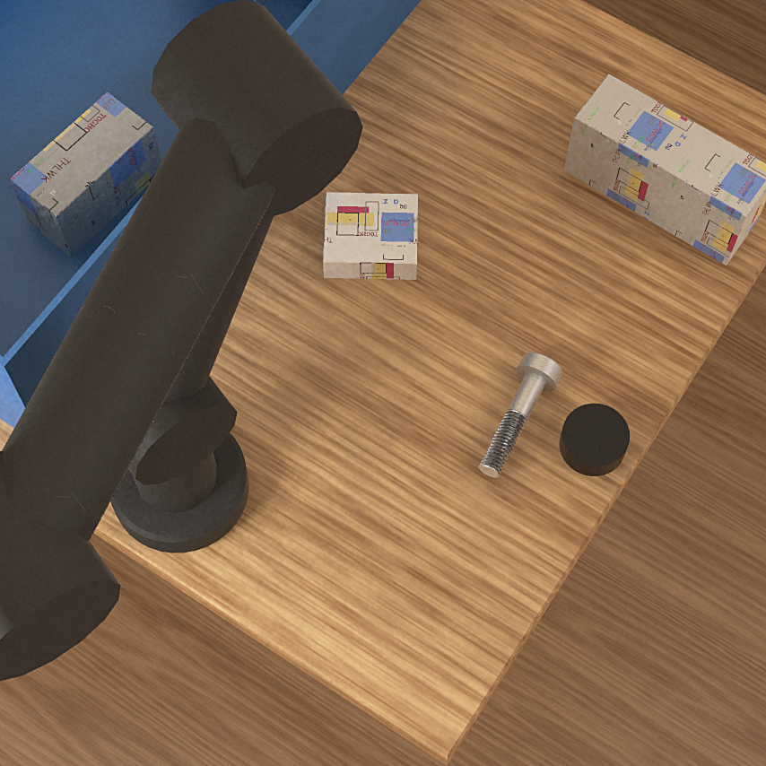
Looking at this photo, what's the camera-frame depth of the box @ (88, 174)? 1.39m
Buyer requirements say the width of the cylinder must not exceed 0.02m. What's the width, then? 0.06m
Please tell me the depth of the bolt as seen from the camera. 1.35m
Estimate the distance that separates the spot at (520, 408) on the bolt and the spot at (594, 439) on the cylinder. 0.07m
